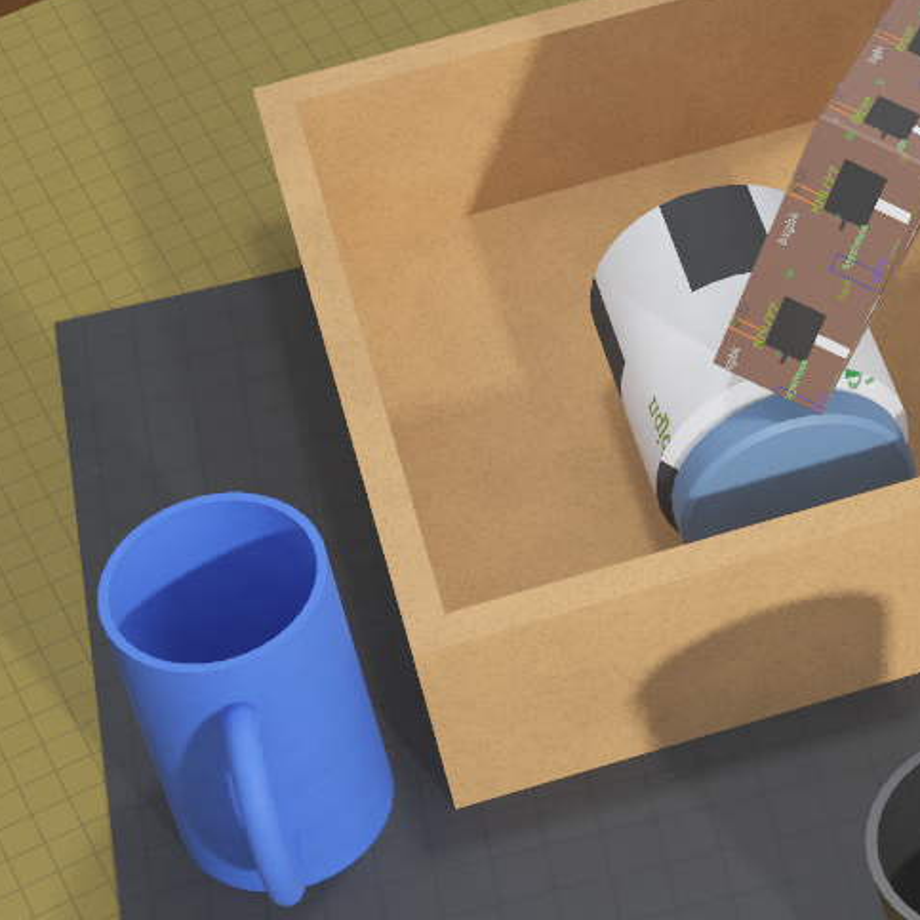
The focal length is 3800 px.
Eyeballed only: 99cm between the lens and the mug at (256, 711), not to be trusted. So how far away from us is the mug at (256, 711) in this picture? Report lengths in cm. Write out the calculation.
Real size ~ 12.3 cm
Opposite edges: (185, 502), (312, 882)
Apparent size = sqrt((312 - 185)**2 + (882 - 502)**2) = 401 px
Depth = focal length * real size / apparent size = 3800 * 12.3 / 401 = 116.6 cm
